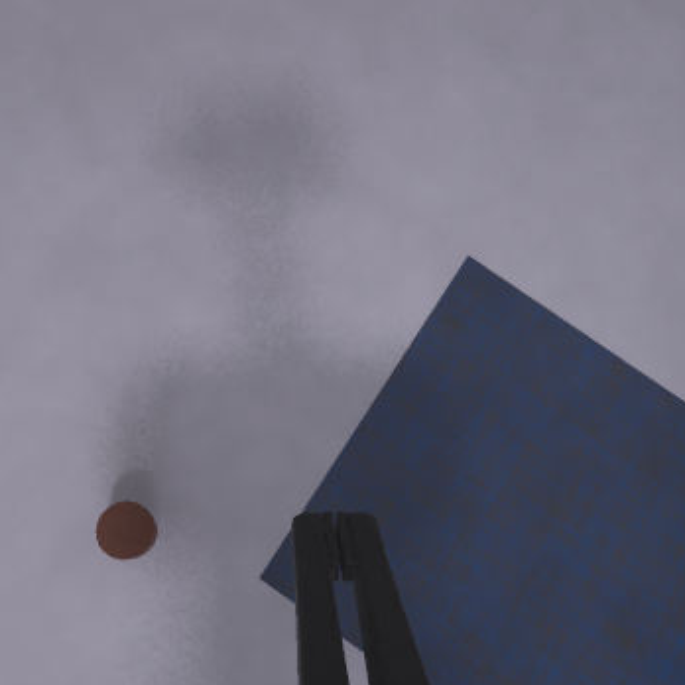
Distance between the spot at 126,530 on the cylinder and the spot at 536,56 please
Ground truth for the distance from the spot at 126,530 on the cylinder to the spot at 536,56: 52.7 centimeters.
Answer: I get 52.7 centimeters.
